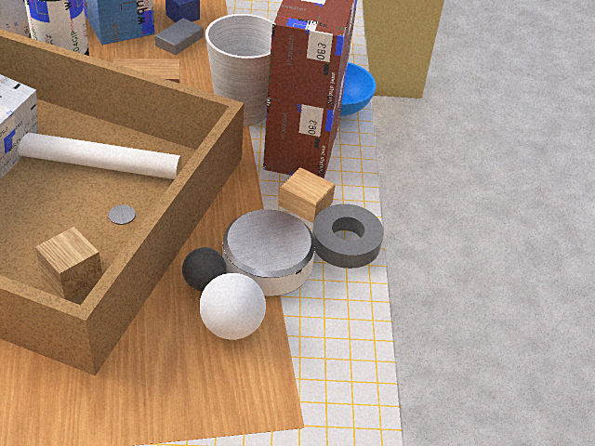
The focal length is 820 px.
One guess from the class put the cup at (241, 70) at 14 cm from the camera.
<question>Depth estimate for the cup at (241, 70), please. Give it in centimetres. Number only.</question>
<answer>85.1</answer>
